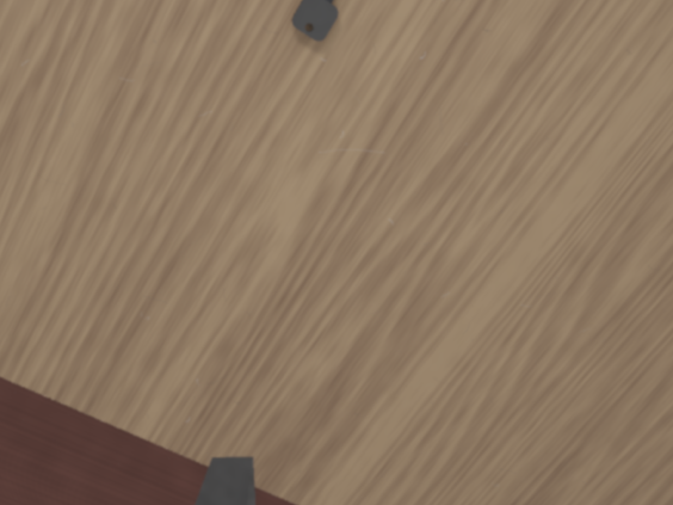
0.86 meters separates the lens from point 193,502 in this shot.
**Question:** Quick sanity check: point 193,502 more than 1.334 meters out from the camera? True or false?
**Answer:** False.

